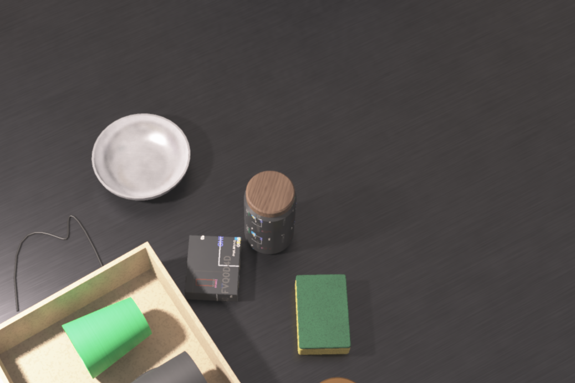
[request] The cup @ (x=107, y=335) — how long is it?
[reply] 0.1m.
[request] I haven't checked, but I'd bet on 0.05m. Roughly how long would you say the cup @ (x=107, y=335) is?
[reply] 0.1m.
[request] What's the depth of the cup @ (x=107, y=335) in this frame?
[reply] 1.22m.
